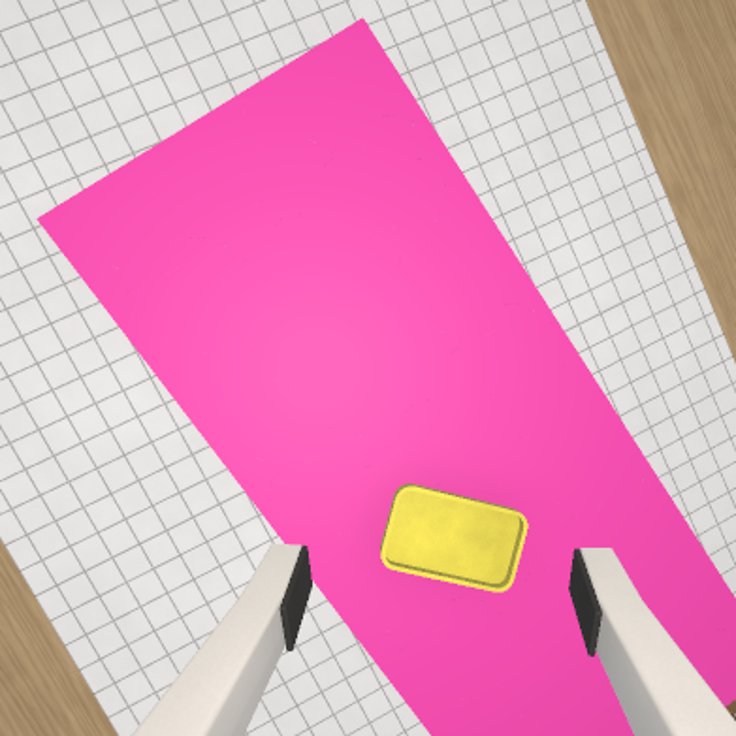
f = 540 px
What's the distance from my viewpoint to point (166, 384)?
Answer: About 39.1cm.
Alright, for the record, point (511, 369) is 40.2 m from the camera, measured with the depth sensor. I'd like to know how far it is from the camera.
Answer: It looks closer to 40.2cm, so I'd double-check that 40.2 m.
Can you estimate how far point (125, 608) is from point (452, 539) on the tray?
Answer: About 23.7cm.
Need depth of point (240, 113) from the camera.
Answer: About 40.1cm.
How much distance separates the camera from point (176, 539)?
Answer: About 38.9cm.
